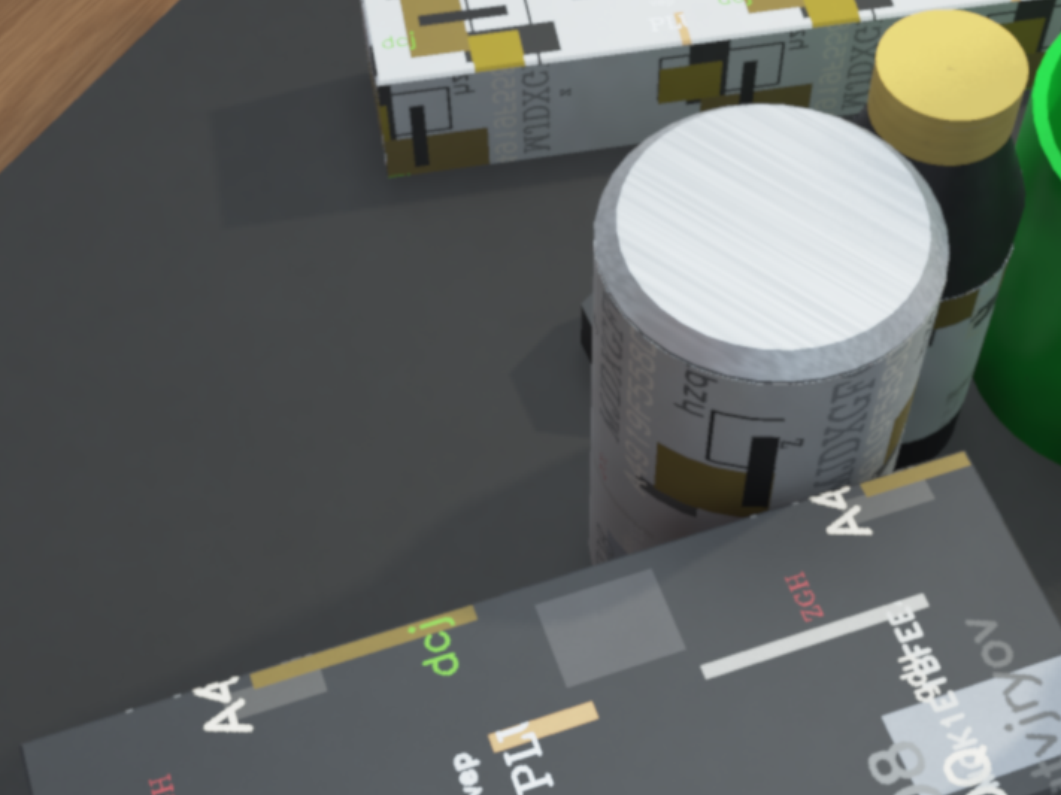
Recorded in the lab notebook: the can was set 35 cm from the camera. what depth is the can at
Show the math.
Distance from the camera ≈ 35.0 cm, as given
Answer: 35.0 cm
